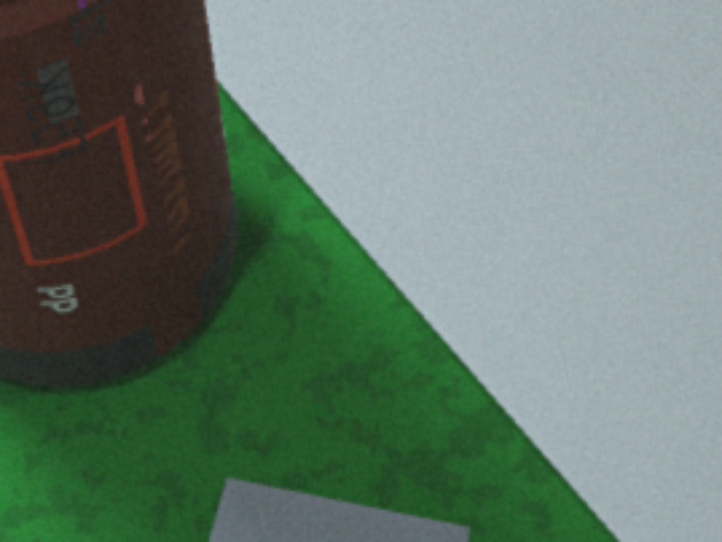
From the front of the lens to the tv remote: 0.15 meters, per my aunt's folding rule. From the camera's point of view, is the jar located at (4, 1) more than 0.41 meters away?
nope
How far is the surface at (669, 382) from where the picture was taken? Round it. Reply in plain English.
About 1.23 meters from the camera.
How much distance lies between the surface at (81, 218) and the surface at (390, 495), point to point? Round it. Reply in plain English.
It comes to 0.09 meters.
